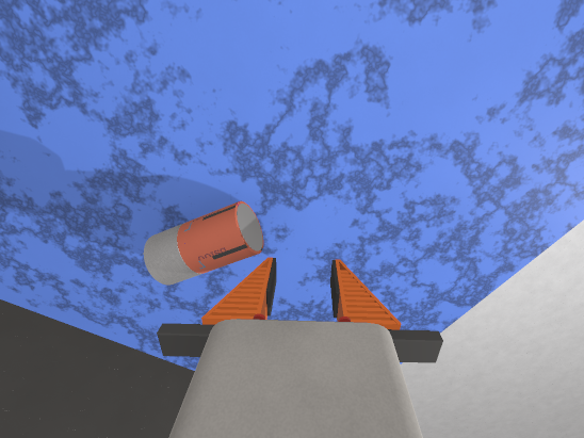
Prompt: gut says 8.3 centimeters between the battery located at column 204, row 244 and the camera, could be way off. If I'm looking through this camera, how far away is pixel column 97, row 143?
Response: 16.7 centimeters

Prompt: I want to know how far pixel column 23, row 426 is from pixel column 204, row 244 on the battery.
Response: 22.6 centimeters

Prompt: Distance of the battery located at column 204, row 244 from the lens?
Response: 15.8 centimeters

